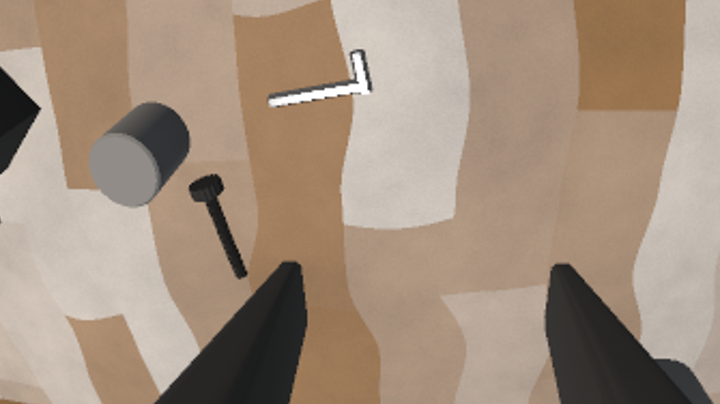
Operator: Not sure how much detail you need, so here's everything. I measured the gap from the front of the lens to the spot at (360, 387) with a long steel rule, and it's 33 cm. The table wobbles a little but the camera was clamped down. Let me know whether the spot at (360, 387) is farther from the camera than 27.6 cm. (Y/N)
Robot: Y
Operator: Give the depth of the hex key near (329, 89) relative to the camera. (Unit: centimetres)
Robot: 24 cm
